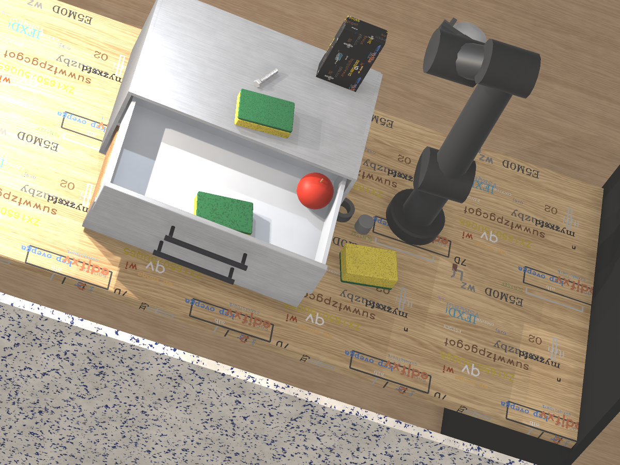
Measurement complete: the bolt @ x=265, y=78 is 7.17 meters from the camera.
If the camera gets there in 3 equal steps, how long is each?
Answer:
That would be 2.39 meters.
